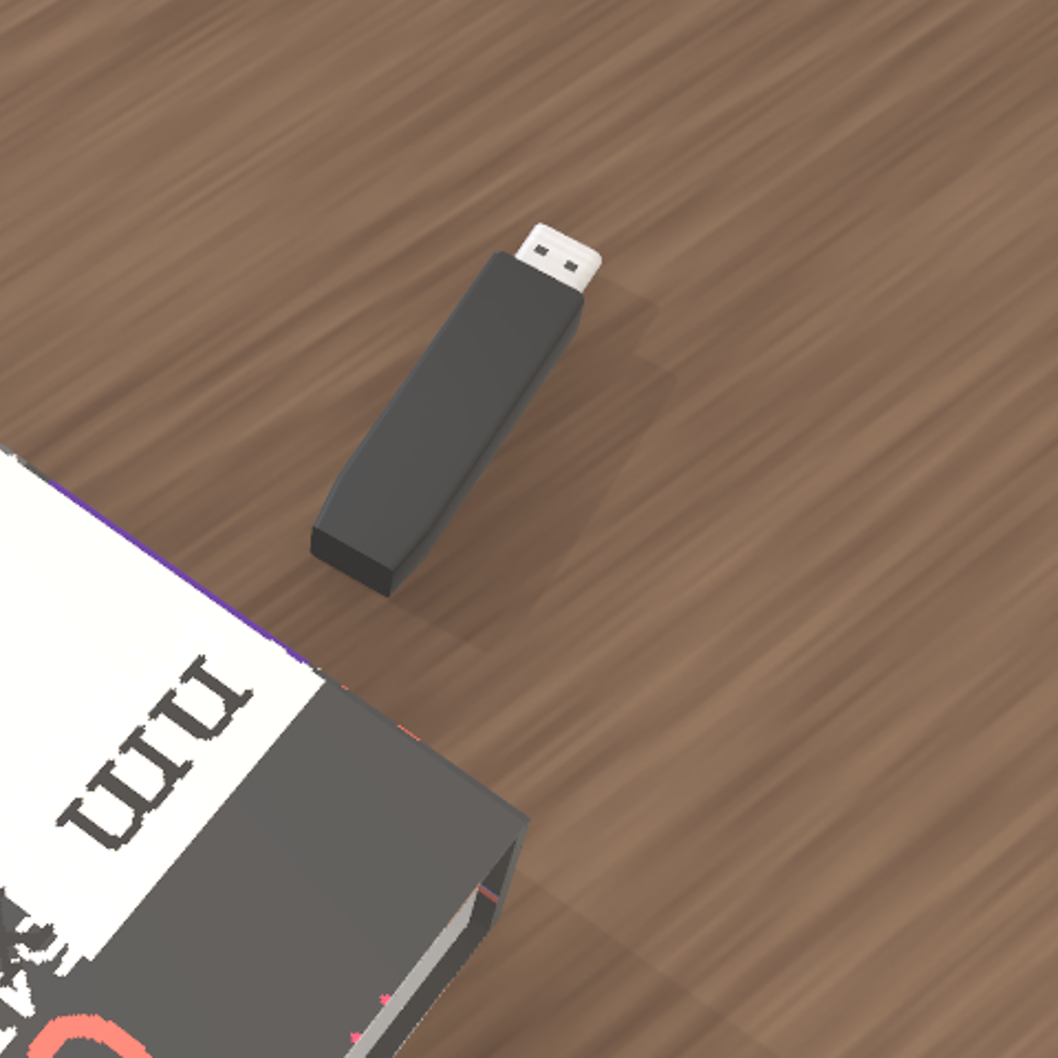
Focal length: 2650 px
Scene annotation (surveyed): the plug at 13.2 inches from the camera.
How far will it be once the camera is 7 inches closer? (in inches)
6.2 inches
